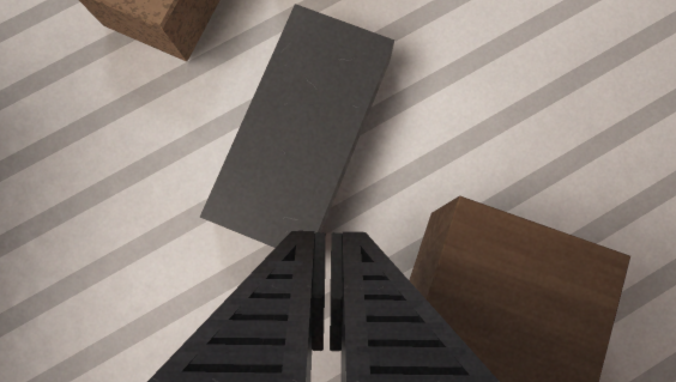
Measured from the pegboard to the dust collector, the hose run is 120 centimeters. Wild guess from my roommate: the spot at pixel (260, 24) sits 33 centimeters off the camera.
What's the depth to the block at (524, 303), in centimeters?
About 11 centimeters
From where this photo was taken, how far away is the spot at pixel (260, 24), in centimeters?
About 16 centimeters
